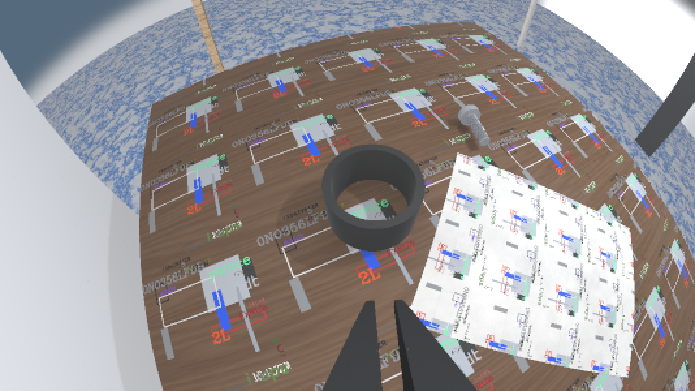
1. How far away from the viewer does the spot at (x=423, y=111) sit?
36.2 cm
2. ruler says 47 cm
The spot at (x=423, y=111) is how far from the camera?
47 cm
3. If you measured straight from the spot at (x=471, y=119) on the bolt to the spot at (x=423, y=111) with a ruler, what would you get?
9 cm
